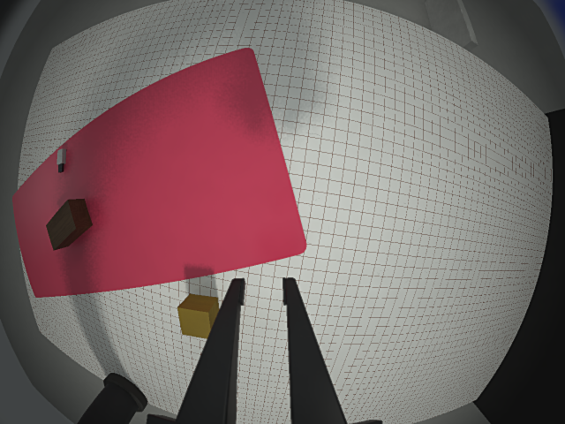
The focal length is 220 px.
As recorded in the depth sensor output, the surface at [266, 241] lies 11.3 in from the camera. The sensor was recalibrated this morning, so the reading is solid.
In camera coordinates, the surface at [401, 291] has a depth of 11.5 in.
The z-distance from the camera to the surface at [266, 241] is 11.3 in.
